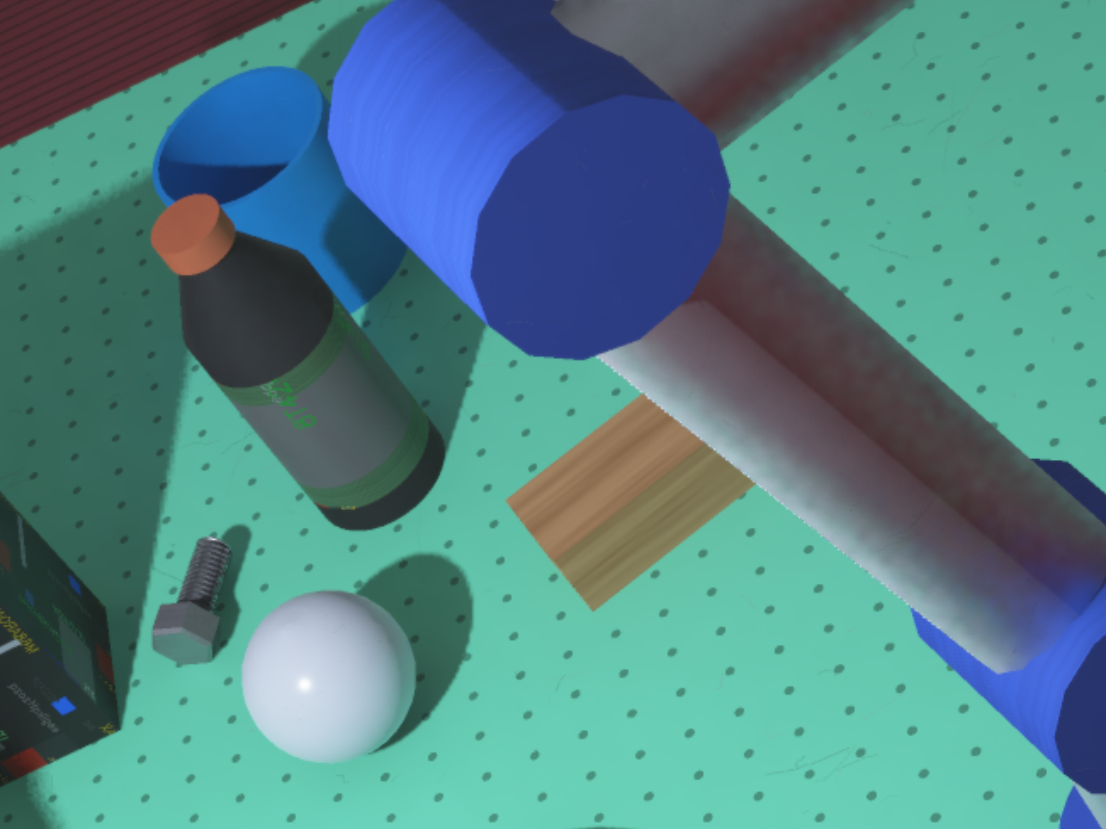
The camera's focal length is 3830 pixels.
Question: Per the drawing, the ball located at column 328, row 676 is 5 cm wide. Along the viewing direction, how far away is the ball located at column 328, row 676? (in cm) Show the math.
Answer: Real size ≈ 5.0 cm, as given
Endpoints: (246, 703), (410, 649)
Apparent size = √((410 − 246)² + (703 − 649)²) = 173 px
Depth = focal length × real size / apparent size = 3830 × 5.0 / 173 = 110.7 cm
